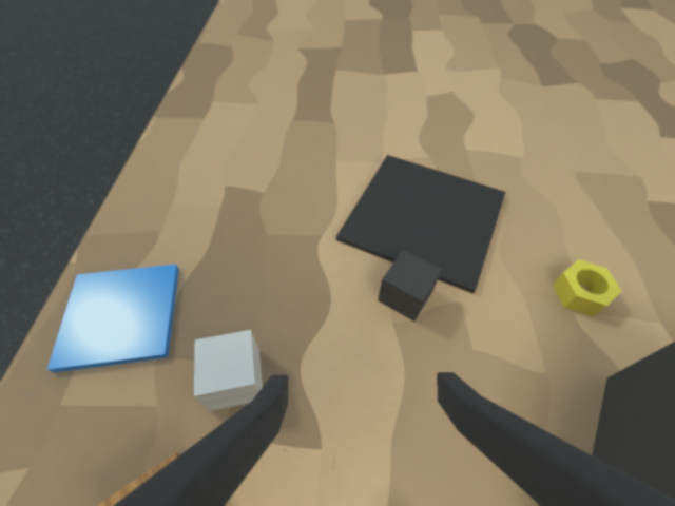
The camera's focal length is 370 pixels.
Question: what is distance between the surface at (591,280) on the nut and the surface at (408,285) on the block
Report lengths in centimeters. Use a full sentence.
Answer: The surface at (591,280) on the nut and the surface at (408,285) on the block are 13.9 centimeters apart.

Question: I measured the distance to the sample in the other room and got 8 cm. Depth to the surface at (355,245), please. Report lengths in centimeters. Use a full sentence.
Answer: In camera coordinates, the surface at (355,245) has a depth of 28.6 centimeters.

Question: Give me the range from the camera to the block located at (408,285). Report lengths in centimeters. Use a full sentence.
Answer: The block located at (408,285) is at a depth of 23.6 centimeters.

